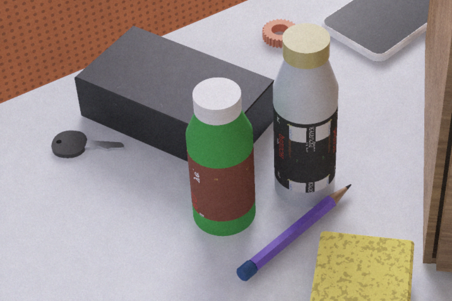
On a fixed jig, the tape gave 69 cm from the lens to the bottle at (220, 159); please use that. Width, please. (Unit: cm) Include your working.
Distance ≈ 69.0 cm (from the question)
Endpoints: (187, 158), (253, 155)
Span in the image = sqrt((253 - 187)^2 + (158 - 155)^2) = 66 px
Focal length ≈ 1030 px
Actual span = distance * span in the image / focal length = 69.0 * 66 / 1030 = 4.4 cm
